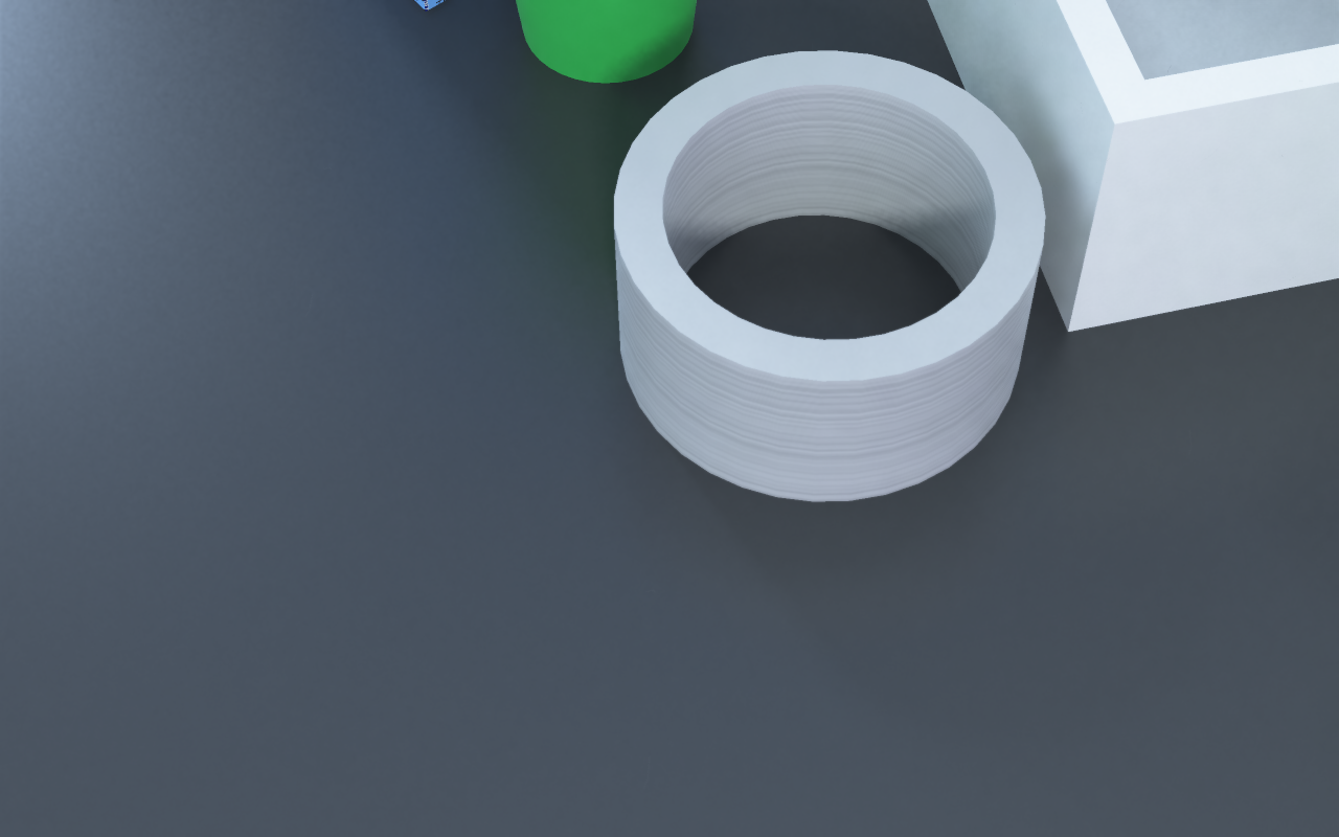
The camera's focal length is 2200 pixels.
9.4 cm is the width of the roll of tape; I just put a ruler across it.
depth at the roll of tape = 54.6 cm
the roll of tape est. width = 9.4 cm
